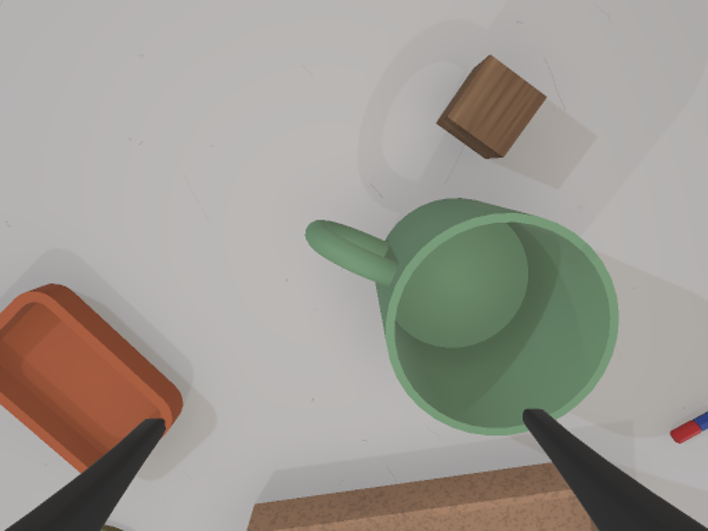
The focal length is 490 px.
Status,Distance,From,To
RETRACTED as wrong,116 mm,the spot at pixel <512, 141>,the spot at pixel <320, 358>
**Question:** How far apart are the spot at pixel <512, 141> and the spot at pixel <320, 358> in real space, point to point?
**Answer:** Around 143 mm.

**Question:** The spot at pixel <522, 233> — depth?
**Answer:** That's 228 mm.

